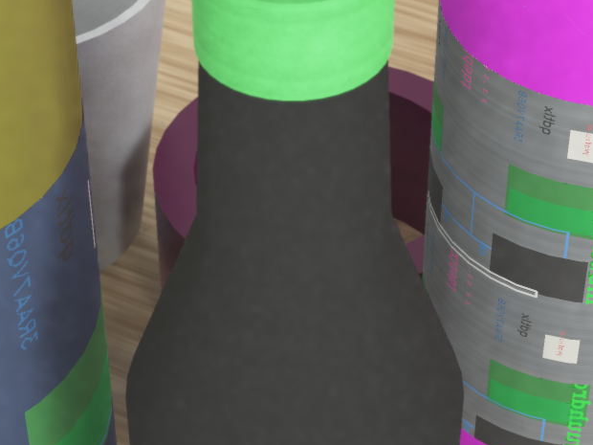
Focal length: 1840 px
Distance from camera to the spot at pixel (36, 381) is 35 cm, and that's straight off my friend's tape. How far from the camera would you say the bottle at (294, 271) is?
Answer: Seen from the camera, the bottle at (294, 271) lies at a depth of 27.4 cm.
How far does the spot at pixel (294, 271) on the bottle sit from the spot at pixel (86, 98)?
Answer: The direct distance between the spot at pixel (294, 271) on the bottle and the spot at pixel (86, 98) works out to 20.9 cm.
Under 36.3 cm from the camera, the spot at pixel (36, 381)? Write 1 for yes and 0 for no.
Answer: 1
